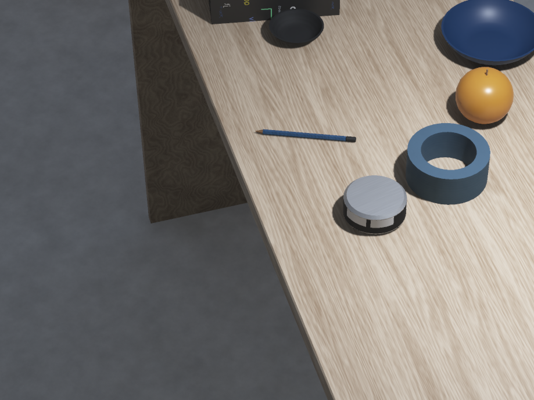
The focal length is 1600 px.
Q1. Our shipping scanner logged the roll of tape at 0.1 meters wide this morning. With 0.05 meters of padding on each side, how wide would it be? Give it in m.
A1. 0.2 meters.

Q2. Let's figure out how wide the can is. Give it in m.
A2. 0.08 meters.

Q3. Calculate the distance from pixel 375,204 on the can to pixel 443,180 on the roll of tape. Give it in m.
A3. 0.09 meters.

